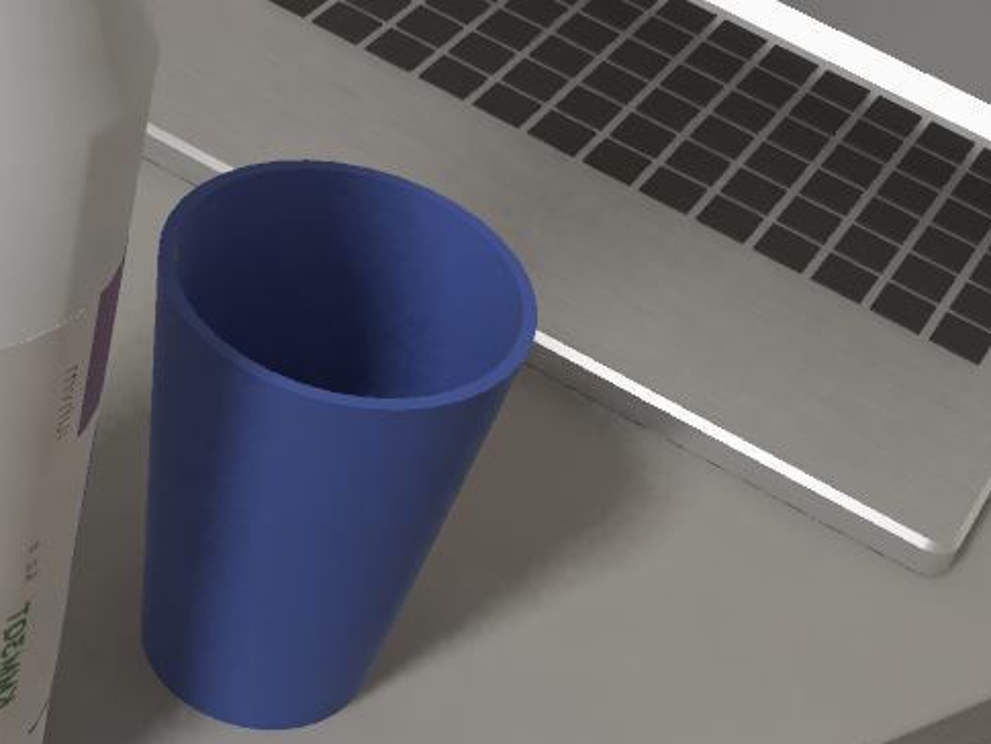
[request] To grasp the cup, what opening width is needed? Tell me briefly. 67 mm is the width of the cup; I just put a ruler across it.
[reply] The width across the cup works out to 67 mm.
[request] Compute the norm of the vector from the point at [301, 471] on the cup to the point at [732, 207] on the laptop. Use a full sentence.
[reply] The segment joining the point at [301, 471] on the cup and the point at [732, 207] on the laptop has a length of 273 mm.
